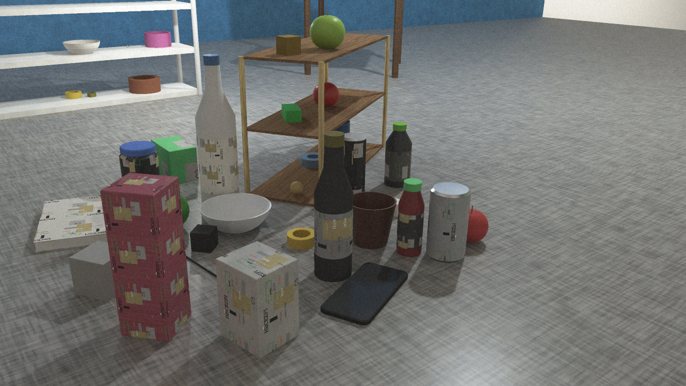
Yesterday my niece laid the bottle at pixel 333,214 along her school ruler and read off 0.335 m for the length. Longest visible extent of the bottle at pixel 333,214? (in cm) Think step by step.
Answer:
True size = 33.5 cm (as stated)
No estimate is needed, so the answer is 33.5 cm.
